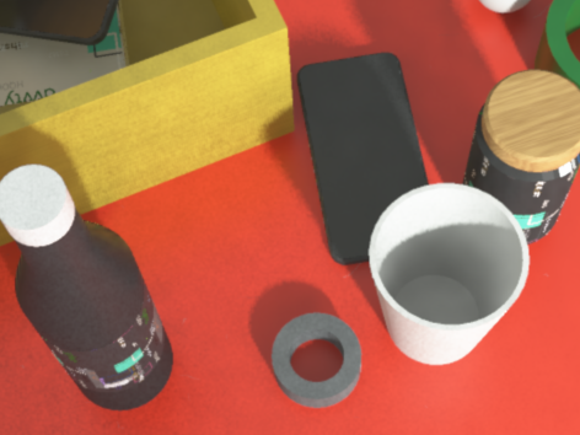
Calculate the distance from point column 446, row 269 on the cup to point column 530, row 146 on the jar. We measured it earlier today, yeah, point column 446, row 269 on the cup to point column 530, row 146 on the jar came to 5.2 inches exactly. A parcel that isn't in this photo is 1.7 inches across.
5.2 inches
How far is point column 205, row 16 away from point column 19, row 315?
10.8 inches
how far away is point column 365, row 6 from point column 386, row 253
10 inches
